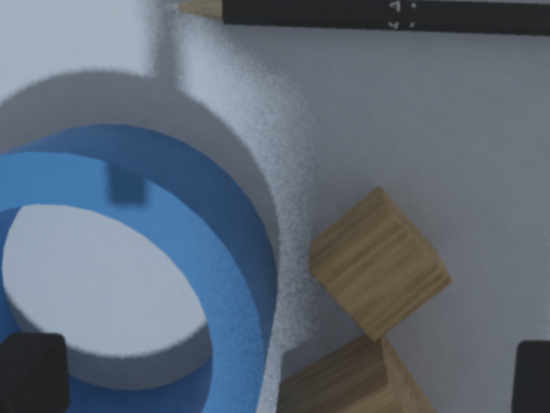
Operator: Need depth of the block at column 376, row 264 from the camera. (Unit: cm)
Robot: 17.5 centimetres
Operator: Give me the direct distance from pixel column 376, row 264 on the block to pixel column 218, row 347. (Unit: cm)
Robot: 4.7 centimetres
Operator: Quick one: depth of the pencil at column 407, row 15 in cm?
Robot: 17.8 centimetres
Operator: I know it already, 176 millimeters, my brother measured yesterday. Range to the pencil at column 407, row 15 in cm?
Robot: 17.6 centimetres
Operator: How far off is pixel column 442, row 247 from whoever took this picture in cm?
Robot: 19.9 centimetres
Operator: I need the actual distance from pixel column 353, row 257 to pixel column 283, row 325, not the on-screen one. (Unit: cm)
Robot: 4.6 centimetres
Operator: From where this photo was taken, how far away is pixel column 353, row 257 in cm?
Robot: 17.4 centimetres
